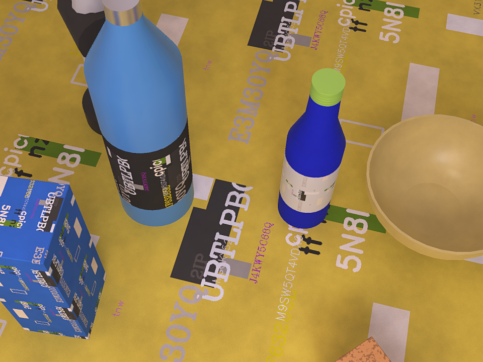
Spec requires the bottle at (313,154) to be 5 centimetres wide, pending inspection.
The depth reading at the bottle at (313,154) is 63 centimetres.
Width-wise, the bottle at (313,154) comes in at 6 centimetres.
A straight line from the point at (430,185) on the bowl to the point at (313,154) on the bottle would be 23 centimetres long.
